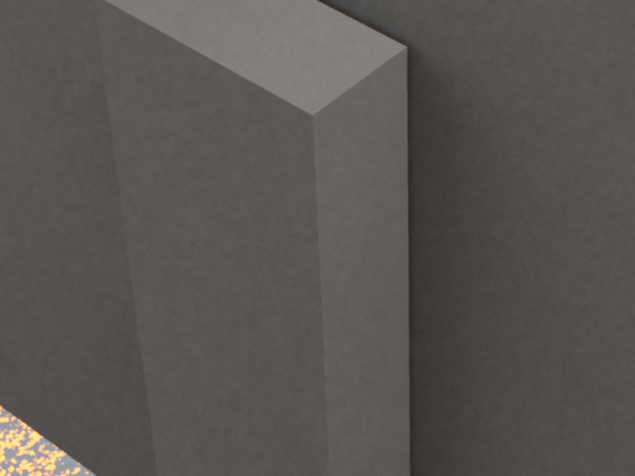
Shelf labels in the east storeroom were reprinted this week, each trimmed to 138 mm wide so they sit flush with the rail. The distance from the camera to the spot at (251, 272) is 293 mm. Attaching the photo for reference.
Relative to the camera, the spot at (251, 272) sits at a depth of 293 mm.
